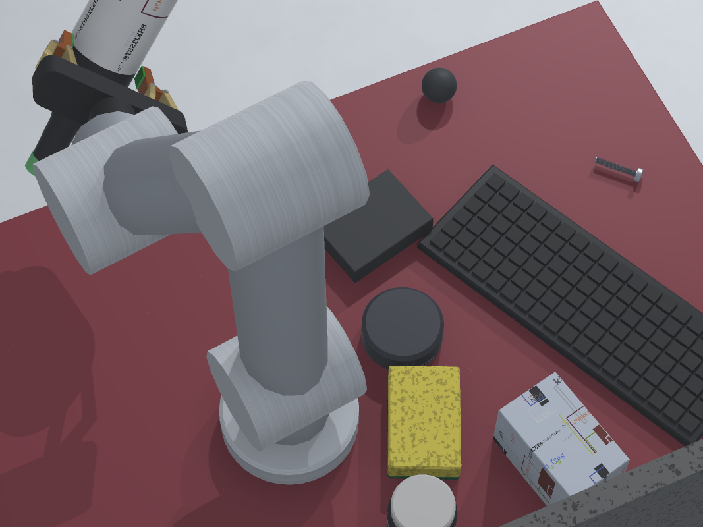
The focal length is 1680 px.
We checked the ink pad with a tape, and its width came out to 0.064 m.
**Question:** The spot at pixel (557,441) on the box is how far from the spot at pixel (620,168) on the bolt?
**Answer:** approx. 0.37 m

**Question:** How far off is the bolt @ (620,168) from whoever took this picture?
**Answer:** approx. 1.85 m

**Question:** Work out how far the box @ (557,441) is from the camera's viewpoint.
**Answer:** approx. 1.63 m

